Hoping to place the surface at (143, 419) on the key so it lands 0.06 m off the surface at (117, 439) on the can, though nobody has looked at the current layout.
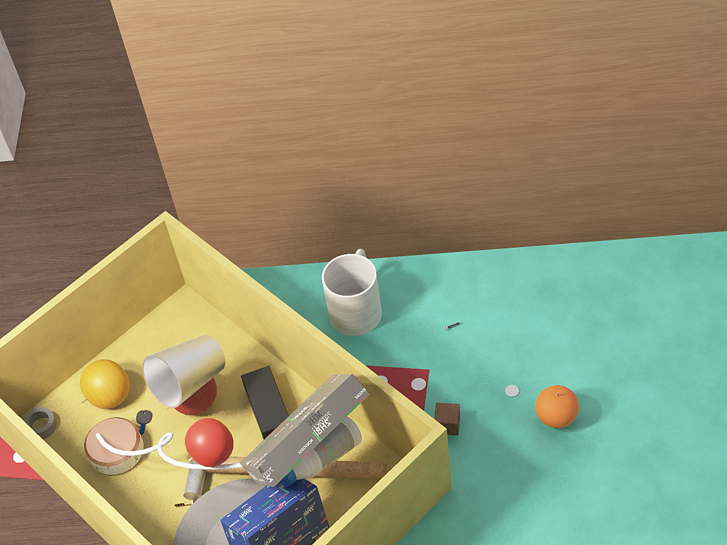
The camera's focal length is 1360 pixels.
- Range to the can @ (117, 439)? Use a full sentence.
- The can @ (117, 439) sits 2.05 m from the camera.
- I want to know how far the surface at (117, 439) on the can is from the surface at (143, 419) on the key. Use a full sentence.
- The surface at (117, 439) on the can and the surface at (143, 419) on the key are 0.07 m apart.
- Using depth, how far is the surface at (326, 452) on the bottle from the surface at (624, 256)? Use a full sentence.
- The Euclidean distance from the surface at (326, 452) on the bottle to the surface at (624, 256) measures 0.63 m.
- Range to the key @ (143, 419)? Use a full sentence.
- The key @ (143, 419) is at a depth of 2.1 m.
